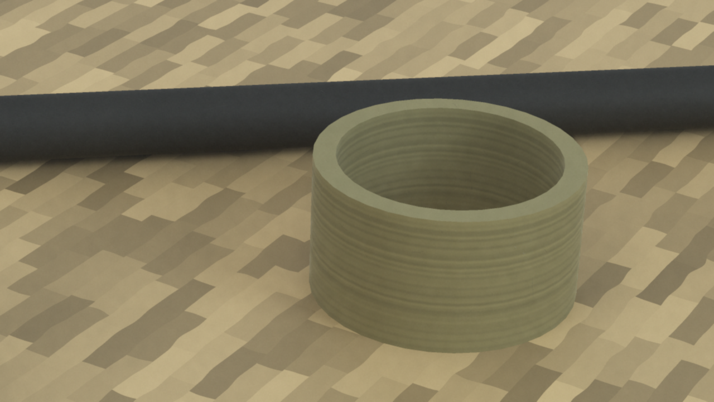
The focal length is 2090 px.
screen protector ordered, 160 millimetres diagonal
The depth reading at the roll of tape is 655 millimetres.
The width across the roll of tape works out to 89 millimetres.
